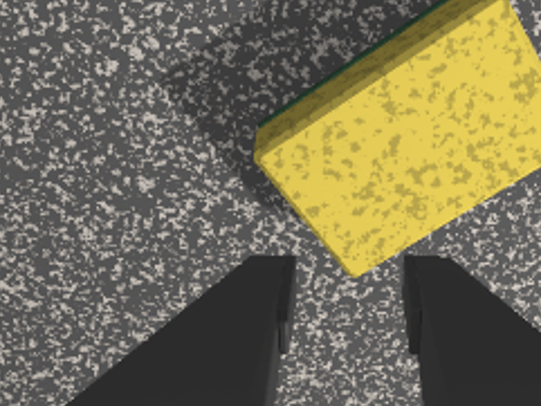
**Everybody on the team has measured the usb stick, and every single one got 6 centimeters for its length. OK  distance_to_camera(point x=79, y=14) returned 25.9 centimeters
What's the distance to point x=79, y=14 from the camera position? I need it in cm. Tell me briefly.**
The depth is 25.9 centimeters.

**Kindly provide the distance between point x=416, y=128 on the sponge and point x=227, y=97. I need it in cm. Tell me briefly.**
Straight line: 8.6 centimeters.

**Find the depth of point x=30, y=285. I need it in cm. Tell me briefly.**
That's 32.2 centimeters.

